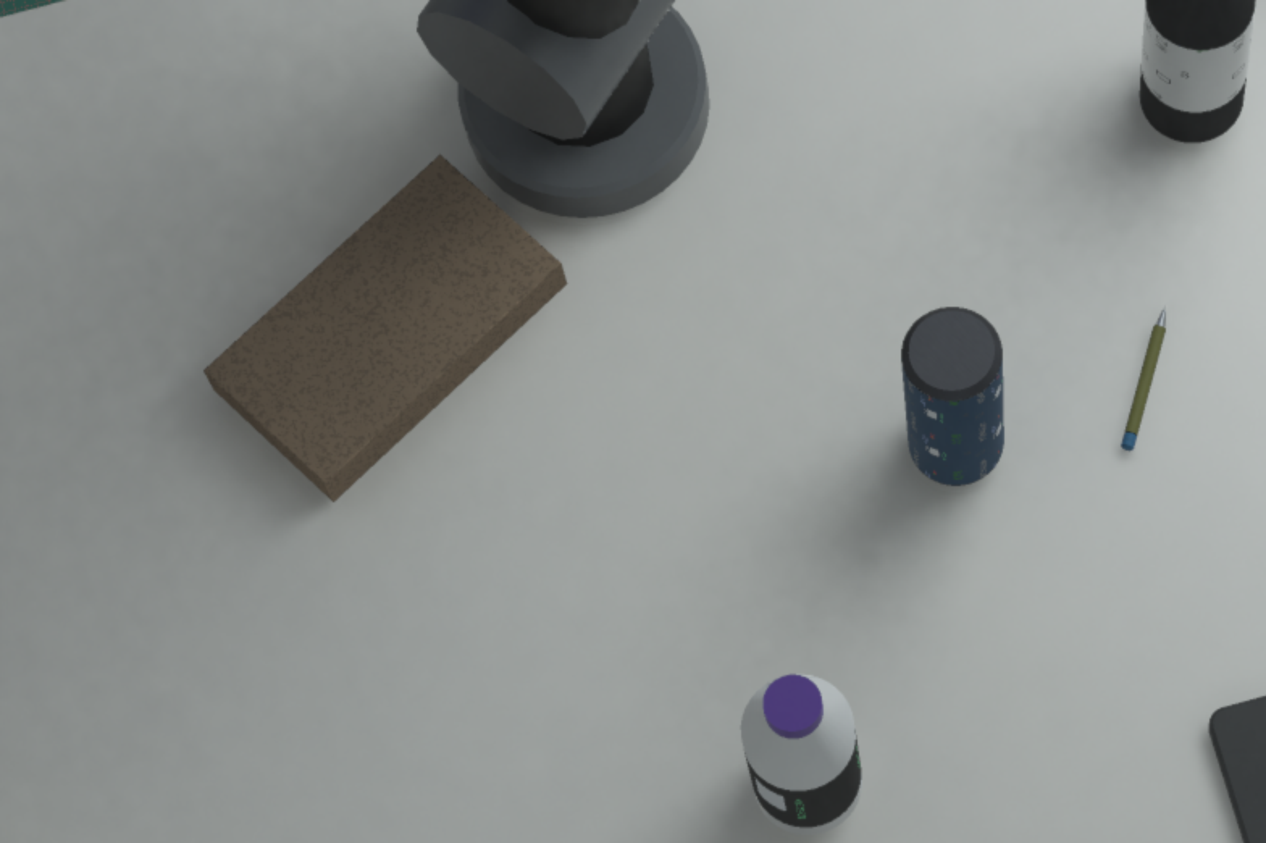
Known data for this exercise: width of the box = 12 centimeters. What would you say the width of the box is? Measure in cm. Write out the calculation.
True size = 12.0 cm (given)
So the width is 12.0 cm.
